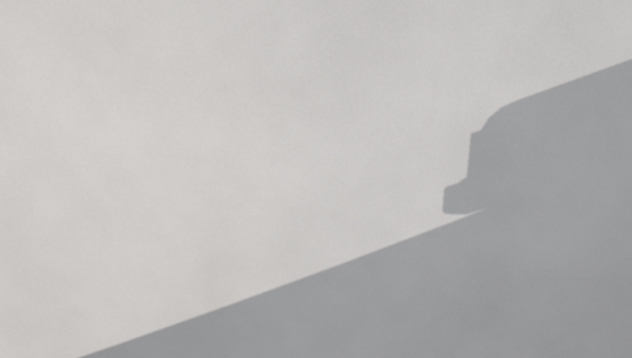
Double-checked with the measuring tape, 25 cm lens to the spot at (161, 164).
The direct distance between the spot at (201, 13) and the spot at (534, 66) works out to 13 cm.
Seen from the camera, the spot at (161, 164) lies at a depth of 25 cm.
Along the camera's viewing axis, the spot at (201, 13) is 23 cm out.
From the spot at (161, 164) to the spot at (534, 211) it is 16 cm.
